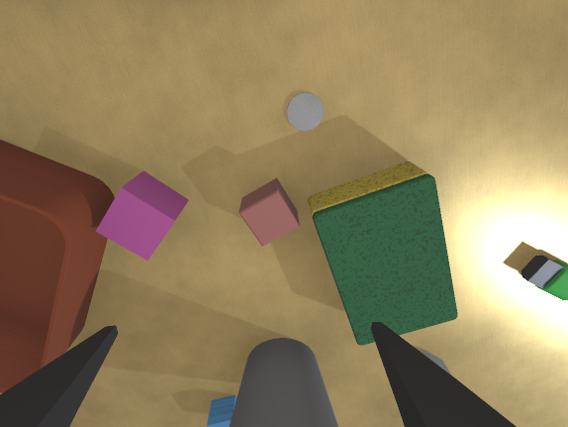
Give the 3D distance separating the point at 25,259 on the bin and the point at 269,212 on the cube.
19.2 cm
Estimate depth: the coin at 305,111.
20.2 cm
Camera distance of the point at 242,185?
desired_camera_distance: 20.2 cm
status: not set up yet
22.2 cm
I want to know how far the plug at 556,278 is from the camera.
24.3 cm
